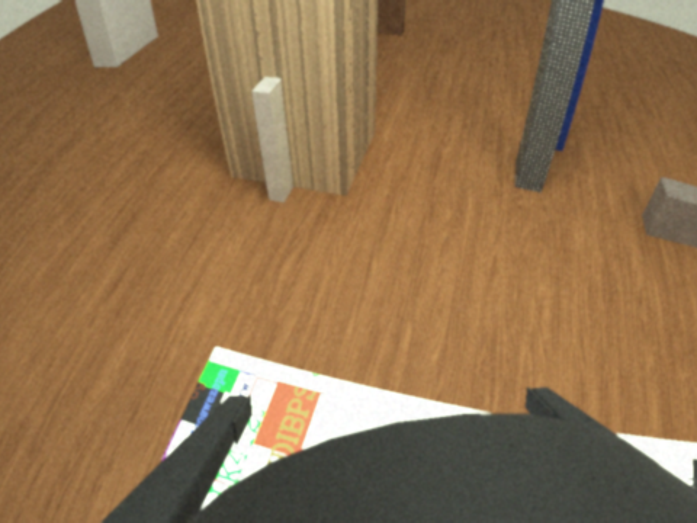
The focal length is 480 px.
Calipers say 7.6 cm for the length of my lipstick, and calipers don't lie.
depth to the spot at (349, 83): 143.9 cm
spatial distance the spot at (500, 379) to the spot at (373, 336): 37.3 cm
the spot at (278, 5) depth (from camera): 123.3 cm
